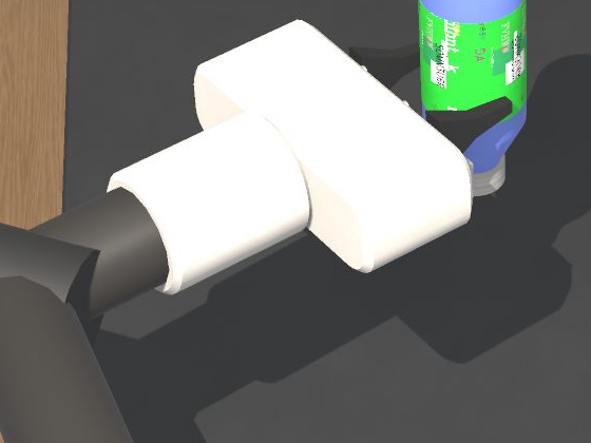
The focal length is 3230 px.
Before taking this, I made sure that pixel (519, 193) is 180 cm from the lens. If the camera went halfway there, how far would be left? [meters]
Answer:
0.9 m
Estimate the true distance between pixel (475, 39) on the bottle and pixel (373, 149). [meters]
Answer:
About 0.08 m
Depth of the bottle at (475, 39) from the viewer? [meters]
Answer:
About 1.56 m
